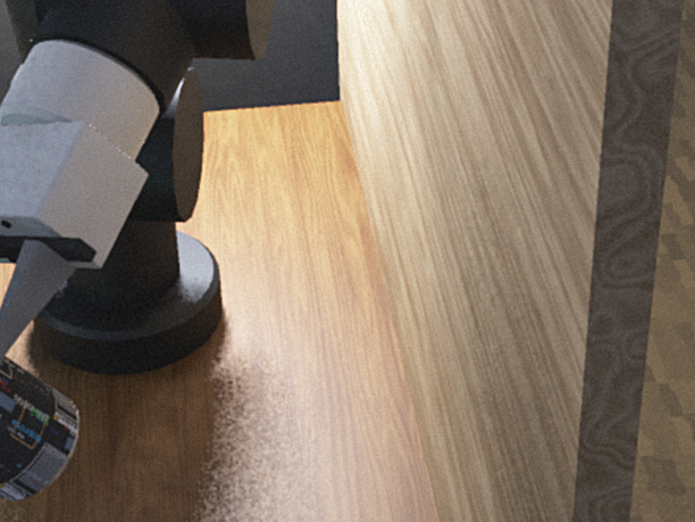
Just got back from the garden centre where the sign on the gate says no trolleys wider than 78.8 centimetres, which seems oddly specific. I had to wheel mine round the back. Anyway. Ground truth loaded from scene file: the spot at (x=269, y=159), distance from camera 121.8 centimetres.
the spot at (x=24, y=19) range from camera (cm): 87.1
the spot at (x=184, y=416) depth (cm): 99
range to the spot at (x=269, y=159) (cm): 121.8
